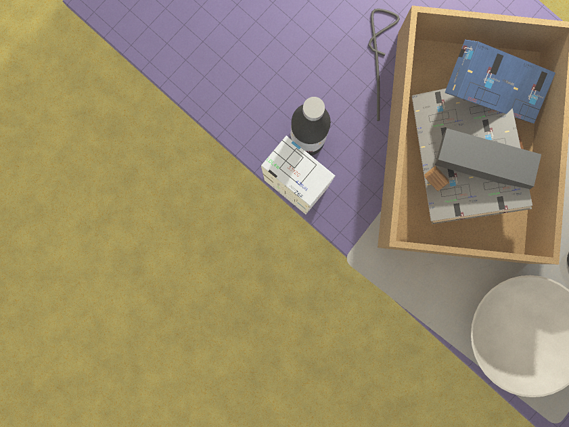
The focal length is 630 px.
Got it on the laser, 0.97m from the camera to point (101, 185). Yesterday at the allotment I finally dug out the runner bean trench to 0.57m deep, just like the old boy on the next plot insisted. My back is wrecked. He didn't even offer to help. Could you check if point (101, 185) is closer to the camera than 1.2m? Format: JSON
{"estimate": true}
